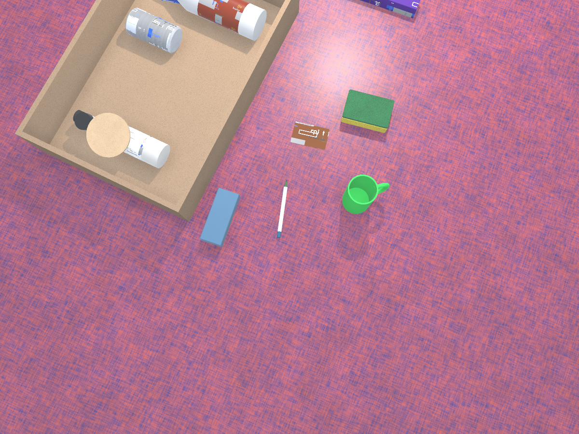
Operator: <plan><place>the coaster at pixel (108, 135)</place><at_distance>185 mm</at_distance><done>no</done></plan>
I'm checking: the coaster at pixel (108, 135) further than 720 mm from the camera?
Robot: yes
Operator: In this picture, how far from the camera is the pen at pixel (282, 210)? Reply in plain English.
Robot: Measured from the camera, the pen at pixel (282, 210) is 1178 mm away.
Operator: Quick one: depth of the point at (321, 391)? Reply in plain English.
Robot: The point at (321, 391) is at a depth of 1115 mm.
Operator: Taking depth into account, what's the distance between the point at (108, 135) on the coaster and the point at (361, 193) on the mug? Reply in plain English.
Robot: Taking depth into account, the point at (108, 135) on the coaster and the point at (361, 193) on the mug are 600 mm apart.
